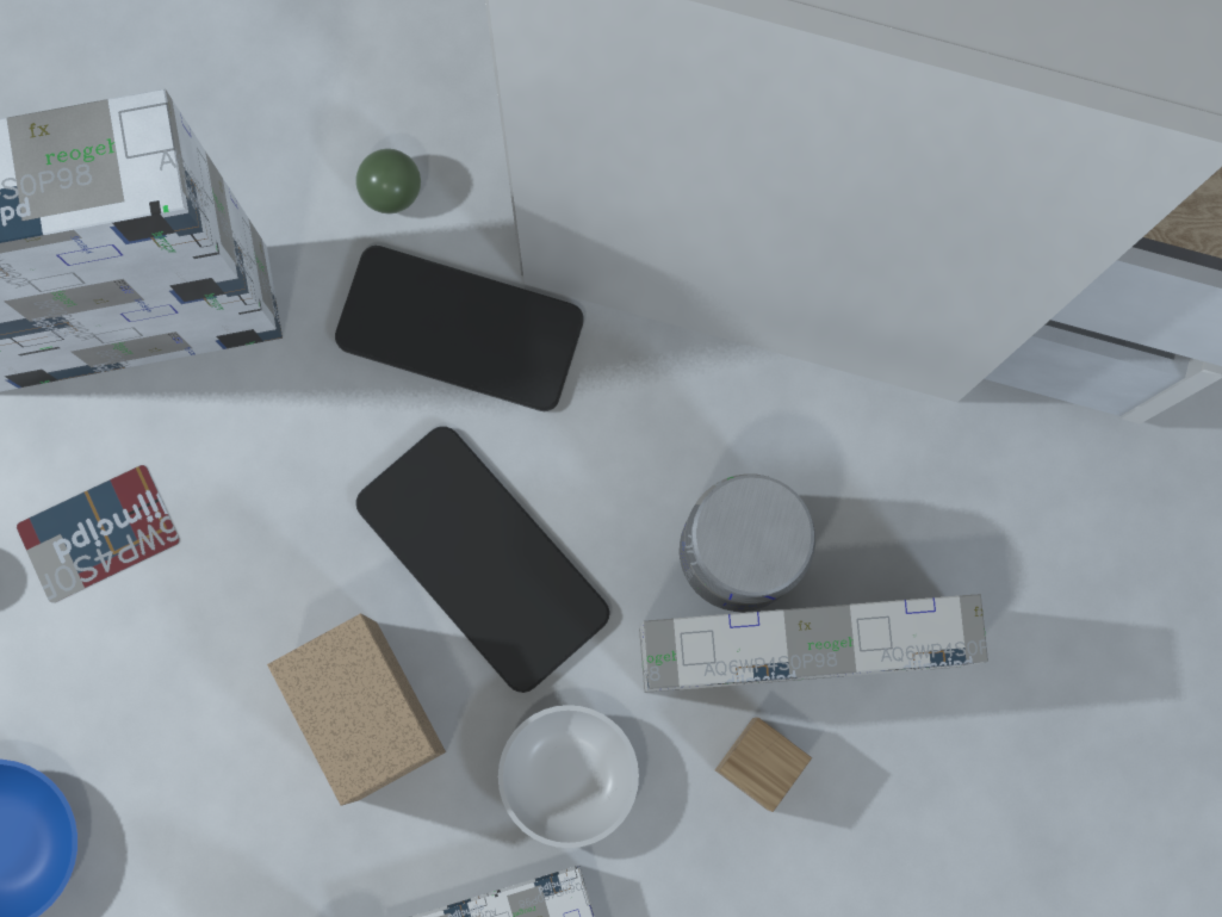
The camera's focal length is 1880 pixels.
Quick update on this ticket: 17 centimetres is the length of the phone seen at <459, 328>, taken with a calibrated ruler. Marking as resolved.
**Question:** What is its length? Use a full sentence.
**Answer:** The overall length of the phone seen at <459, 328> works out to 17 centimetres.

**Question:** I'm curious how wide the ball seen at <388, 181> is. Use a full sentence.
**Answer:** Width-wise, the ball seen at <388, 181> comes in at 4.6 centimetres.

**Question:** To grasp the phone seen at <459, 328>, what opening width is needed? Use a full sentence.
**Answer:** The physical width of the phone seen at <459, 328> comes out to 8.2 centimetres.

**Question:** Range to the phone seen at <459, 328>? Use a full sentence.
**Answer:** The camera sees the phone seen at <459, 328> at a depth of 136.8 centimetres.

